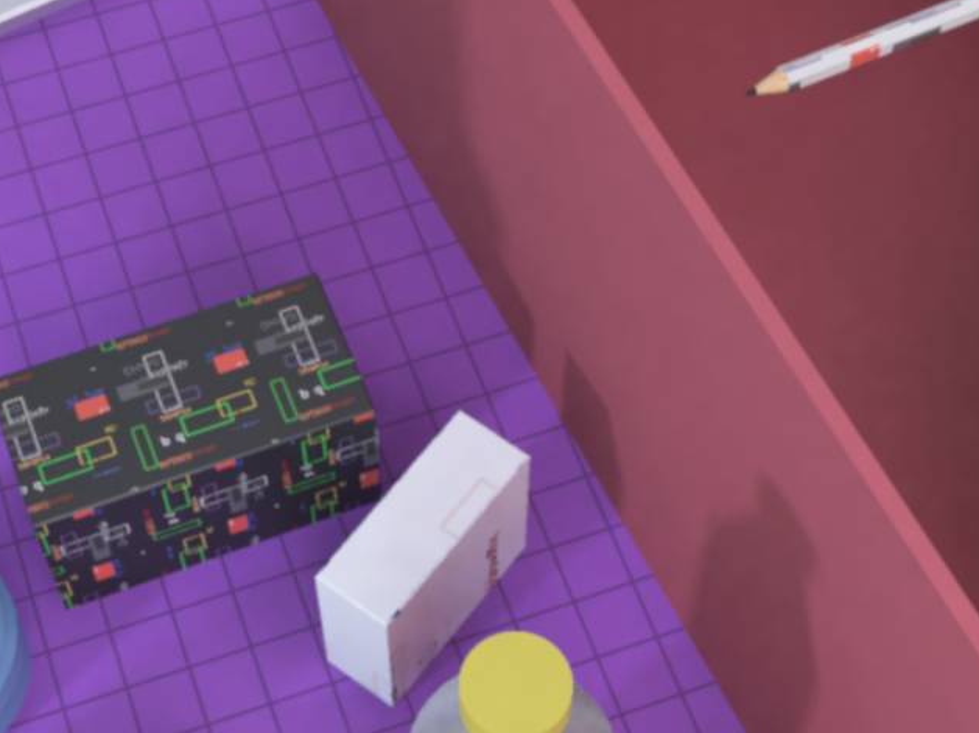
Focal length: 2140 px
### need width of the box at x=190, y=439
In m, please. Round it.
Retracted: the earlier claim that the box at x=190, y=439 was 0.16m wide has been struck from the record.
0.12m.

